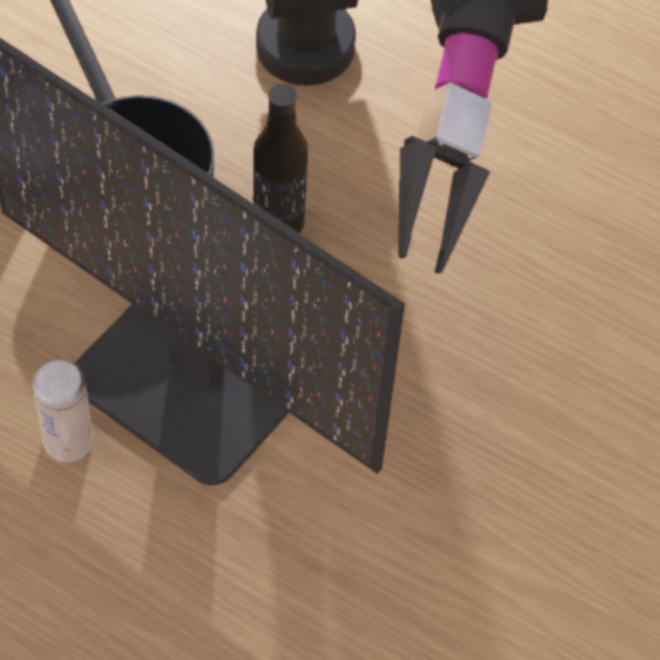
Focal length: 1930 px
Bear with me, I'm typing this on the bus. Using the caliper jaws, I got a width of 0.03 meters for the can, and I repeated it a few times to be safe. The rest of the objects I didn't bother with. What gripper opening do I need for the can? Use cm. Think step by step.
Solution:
Actual size = 3.0 cm (your figure)
So the width is 3.0 cm.
